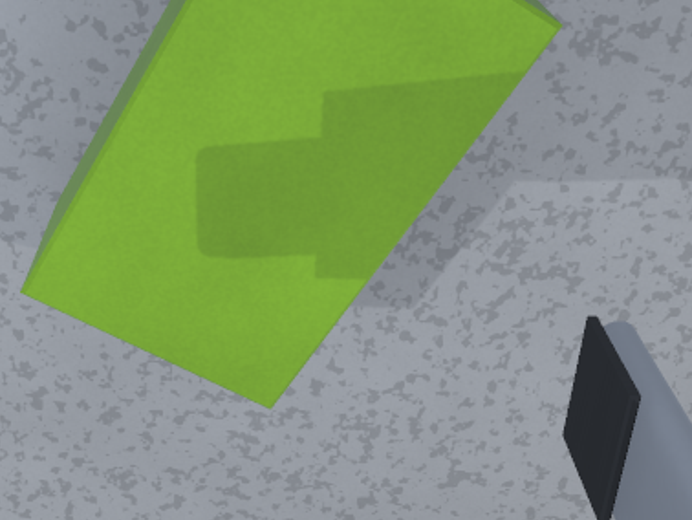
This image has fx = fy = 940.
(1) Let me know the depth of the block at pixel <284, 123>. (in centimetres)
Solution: 14 centimetres
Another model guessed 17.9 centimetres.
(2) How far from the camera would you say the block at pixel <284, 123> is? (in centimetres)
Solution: 14 centimetres
